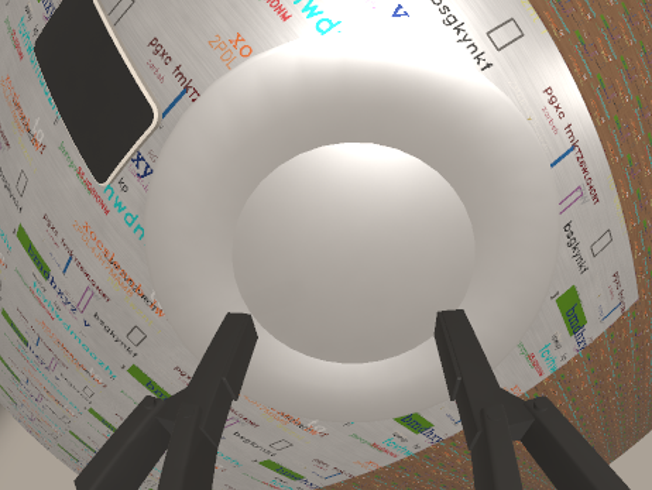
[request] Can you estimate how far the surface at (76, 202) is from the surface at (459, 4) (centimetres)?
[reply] 28.2
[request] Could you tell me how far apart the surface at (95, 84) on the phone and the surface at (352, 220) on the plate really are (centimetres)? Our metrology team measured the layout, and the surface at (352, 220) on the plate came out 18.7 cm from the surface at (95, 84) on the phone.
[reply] 18.7
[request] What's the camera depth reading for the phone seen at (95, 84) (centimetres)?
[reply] 14.3
